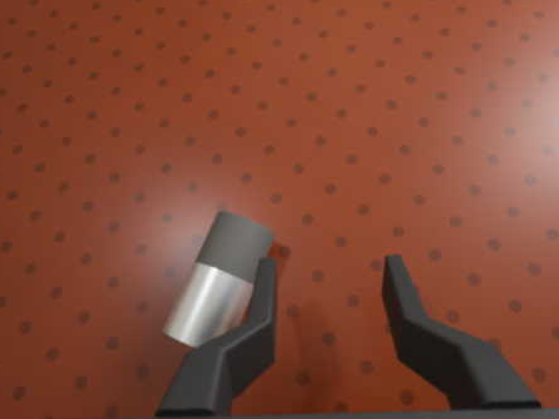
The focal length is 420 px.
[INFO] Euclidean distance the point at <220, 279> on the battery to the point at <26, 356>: 3.7 inches
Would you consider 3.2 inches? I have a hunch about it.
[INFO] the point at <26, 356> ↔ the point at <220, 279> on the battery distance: 3.7 inches
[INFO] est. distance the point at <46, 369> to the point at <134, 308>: 1.6 inches
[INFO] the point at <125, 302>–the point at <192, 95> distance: 4.1 inches
